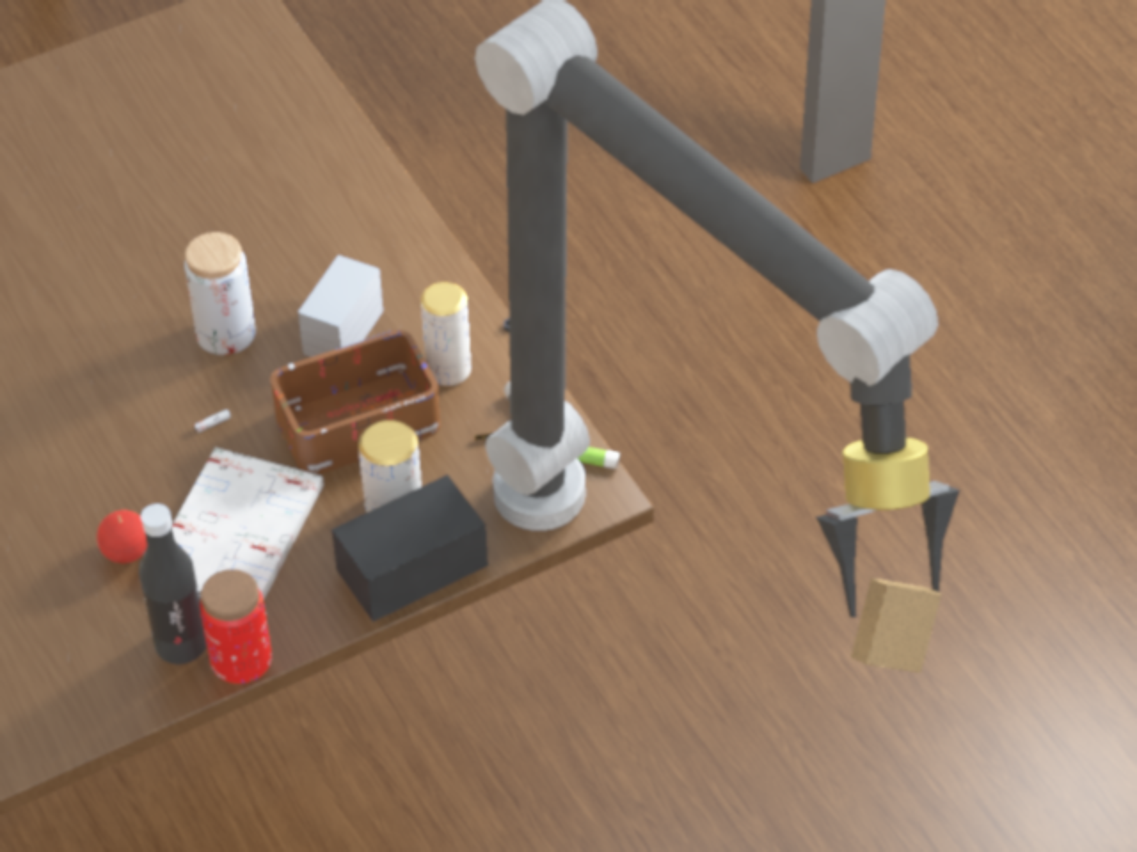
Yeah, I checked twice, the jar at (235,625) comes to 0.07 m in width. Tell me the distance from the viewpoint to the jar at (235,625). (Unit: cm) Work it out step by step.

Real size = 7.0 cm (your figure)
Opposite edges: (204, 631), (265, 621)
Size in pixels = √((265 - 204)² + (631 - 621)²) = 62 px
Focal length ≈ 2880 px
Distance from the camera = focal length · real size / size in pixels = 2880 · 7.0 / 62 = 325.2 cm
